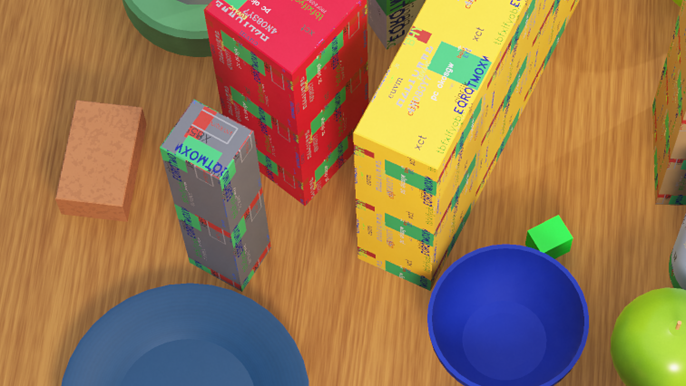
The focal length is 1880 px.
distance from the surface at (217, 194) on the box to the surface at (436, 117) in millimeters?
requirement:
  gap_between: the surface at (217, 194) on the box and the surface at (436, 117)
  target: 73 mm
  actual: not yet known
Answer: 141
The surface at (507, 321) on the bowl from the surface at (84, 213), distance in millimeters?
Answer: 300
